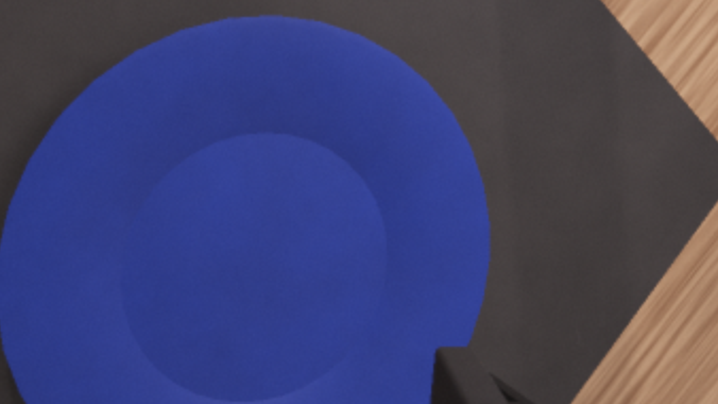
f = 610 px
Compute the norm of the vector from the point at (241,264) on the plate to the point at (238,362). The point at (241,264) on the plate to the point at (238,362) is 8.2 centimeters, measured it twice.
8.2 centimeters.
